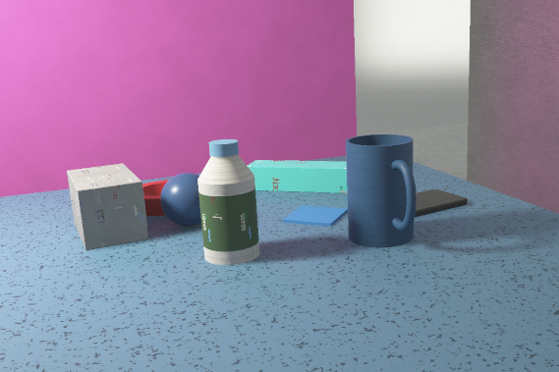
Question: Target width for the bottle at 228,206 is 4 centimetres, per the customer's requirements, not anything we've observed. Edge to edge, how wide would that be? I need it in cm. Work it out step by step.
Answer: Depth ≈ 63.4 cm
Opposite edges: (199, 204), (255, 199)
Apparent size = √((255 − 199)² + (204 − 199)²) = 56 px
Focal length ≈ 610 px
True size = depth × apparent size / focal length = 63.4 × 56 / 610 = 5.8 cm
